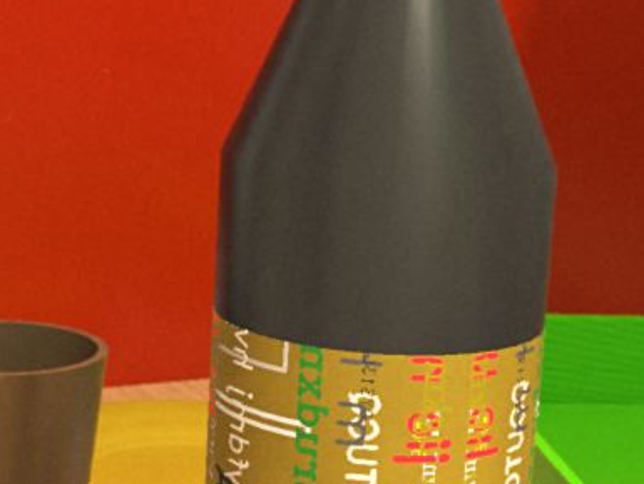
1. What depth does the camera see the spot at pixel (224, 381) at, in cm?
About 39.7cm.
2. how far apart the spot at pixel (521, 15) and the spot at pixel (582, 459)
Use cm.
About 26.6cm.
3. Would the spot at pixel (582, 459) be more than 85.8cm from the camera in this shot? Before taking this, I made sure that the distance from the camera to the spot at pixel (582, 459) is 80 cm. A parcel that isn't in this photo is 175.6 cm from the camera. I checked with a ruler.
No.
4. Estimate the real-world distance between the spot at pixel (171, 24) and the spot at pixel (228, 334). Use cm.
About 48.3cm.
